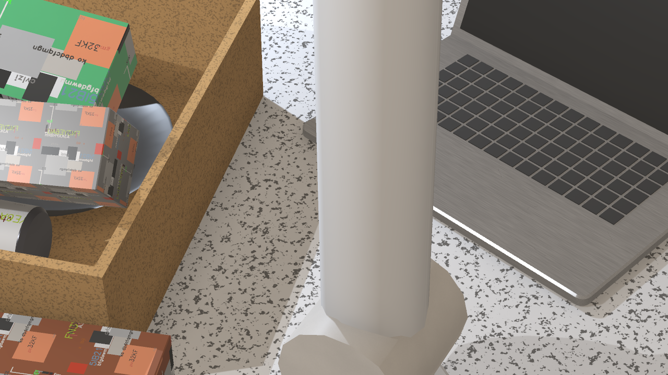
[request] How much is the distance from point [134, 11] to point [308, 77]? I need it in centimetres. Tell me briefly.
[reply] About 19 cm.
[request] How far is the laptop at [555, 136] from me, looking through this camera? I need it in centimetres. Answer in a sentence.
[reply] Its depth is about 127.9 cm.
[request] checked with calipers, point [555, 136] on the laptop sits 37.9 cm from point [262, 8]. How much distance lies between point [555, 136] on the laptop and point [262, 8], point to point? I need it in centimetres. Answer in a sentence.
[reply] It comes to 37.9 cm.
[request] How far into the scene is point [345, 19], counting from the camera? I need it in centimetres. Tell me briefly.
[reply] Depth: 75 cm.
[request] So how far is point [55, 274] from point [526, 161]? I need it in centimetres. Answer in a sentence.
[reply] I get 47.3 cm.
